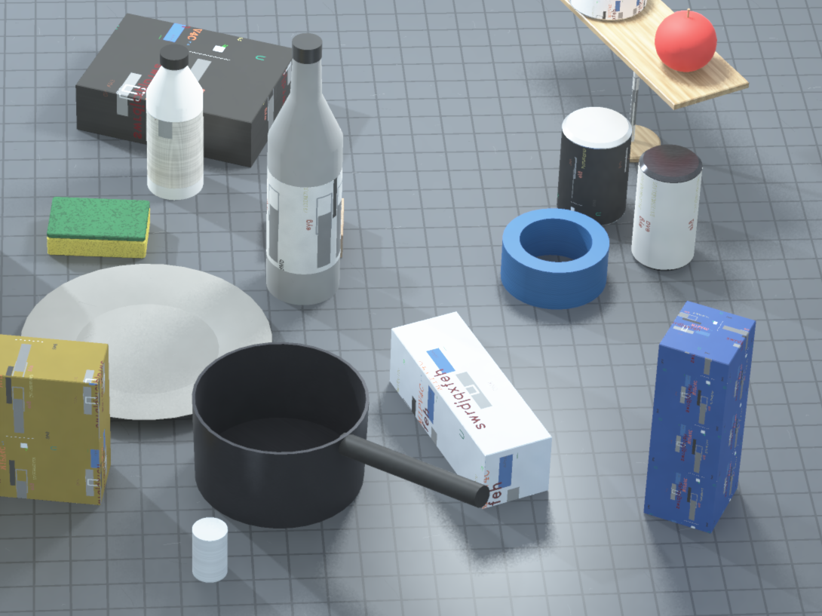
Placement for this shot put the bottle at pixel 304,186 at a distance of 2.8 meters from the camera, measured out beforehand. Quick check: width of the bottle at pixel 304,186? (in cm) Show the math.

Distance from the camera = 280.0 cm (given)
Opposite edges: (267, 168), (341, 170)
Size in pixels = √((341 − 267)² + (170 − 168)²) = 74 px
Focal length ≈ 3750 px
Actual size = distance from the camera × size in pixels ÷ focal length = 280.0 × 74 ÷ 3750 = 5.5 cm
